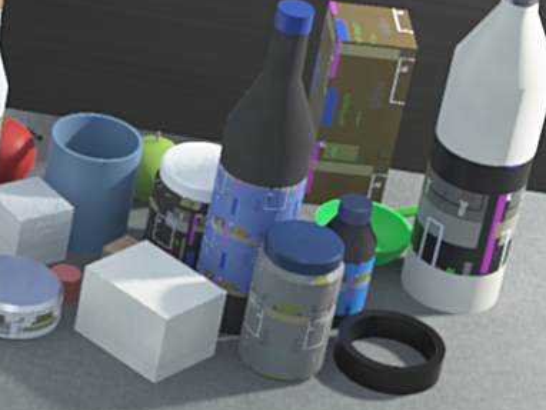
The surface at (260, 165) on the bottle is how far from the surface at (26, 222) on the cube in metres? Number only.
0.22
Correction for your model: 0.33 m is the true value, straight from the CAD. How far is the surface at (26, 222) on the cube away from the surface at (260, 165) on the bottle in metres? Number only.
0.33
